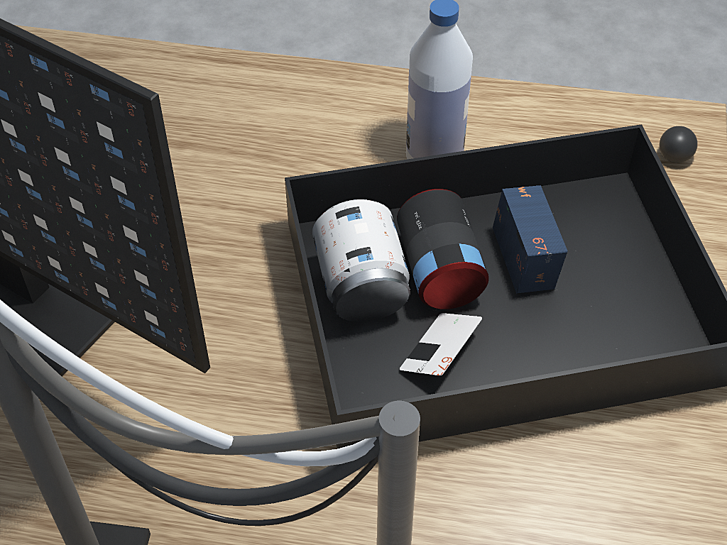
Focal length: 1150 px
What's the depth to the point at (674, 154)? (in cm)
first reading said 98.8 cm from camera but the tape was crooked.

130.9 cm

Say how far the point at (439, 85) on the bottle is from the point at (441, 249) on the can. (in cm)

18.6 cm

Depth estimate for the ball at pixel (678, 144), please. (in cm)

130.3 cm

